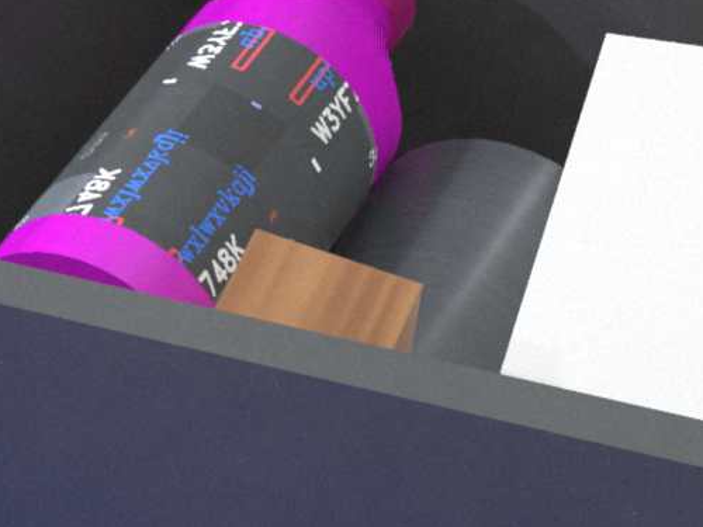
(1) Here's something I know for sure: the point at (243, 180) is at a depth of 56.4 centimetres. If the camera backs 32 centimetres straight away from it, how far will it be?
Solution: It works out to 88.4 centimetres.
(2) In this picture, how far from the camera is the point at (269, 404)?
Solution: 46.9 centimetres from the camera.
